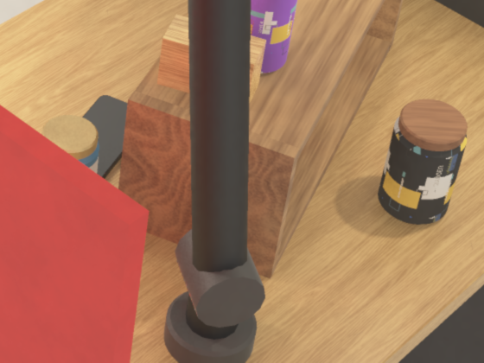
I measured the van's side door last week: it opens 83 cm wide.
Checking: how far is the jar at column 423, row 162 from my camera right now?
183 cm

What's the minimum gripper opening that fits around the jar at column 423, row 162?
8 cm

